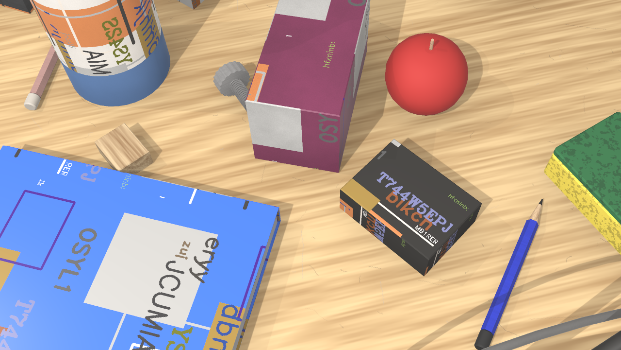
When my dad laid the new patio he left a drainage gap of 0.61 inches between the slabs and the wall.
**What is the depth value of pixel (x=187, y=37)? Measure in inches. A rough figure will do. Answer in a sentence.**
That's 25 inches.

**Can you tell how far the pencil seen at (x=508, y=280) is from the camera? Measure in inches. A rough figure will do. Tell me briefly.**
Around 19 inches.

